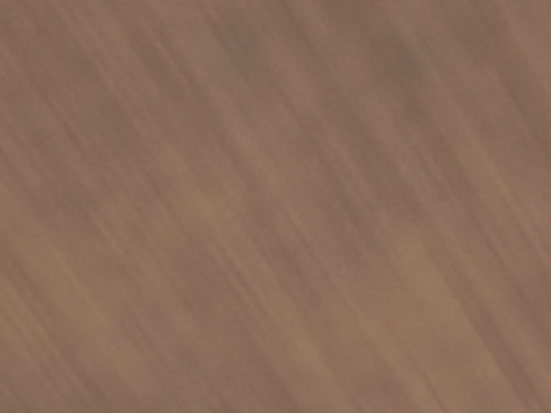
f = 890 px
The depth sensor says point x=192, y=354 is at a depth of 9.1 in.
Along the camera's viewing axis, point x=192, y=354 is 9.1 in out.
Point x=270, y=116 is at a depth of 8.8 in.
